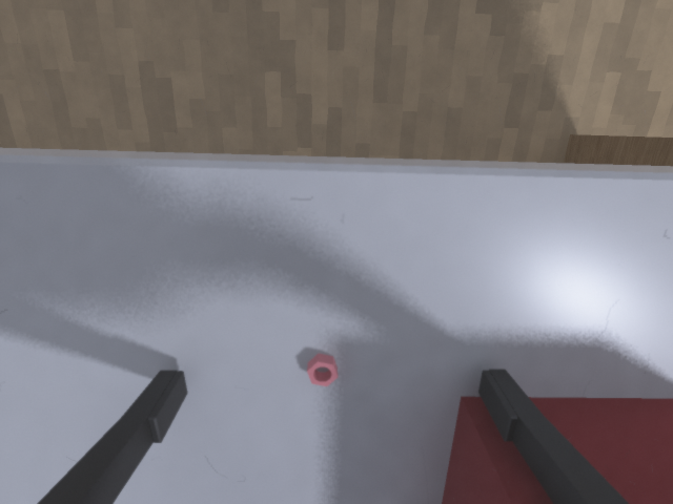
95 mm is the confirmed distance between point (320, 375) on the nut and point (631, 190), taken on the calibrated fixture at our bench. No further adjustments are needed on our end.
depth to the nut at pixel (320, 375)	102 mm.
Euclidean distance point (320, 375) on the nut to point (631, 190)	95 mm.
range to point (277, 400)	107 mm.
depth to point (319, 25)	652 mm.
